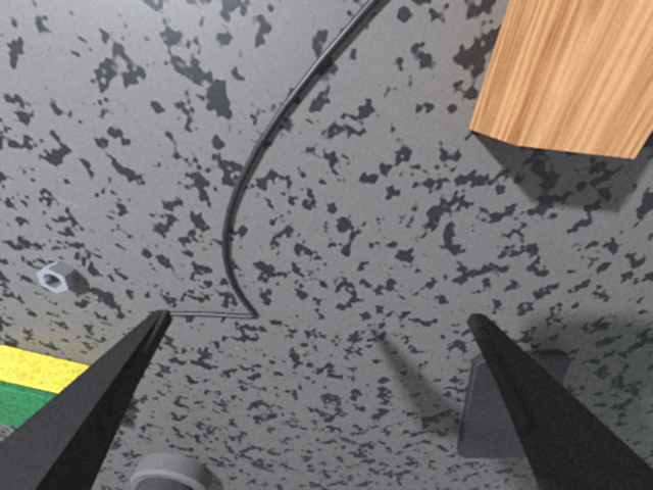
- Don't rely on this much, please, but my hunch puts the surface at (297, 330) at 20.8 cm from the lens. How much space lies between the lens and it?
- approximately 23.4 cm
